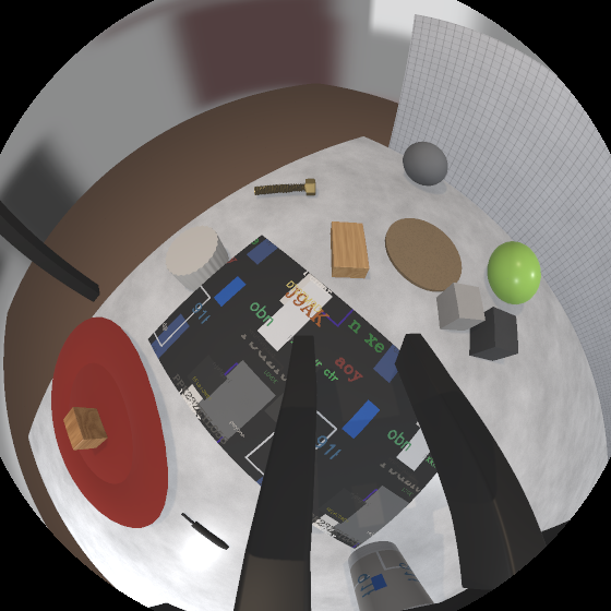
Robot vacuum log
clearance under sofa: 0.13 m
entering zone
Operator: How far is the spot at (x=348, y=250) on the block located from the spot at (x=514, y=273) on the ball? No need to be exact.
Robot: About 0.17 m
